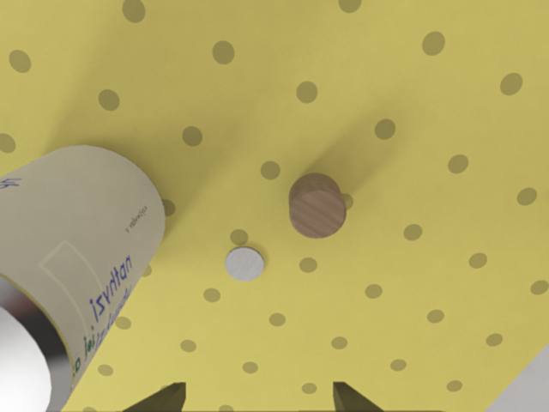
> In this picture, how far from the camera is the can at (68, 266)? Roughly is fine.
12 cm
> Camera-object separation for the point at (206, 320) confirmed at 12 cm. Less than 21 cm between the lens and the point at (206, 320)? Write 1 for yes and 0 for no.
1
